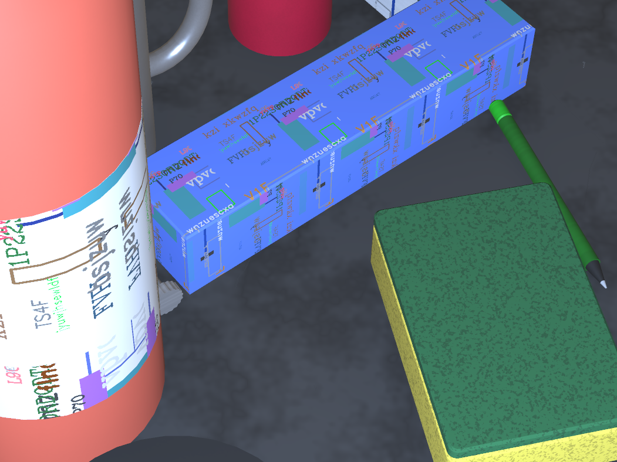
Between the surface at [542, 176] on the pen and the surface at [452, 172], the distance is 38 mm.
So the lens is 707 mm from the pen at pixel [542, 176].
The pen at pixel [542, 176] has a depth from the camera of 707 mm.
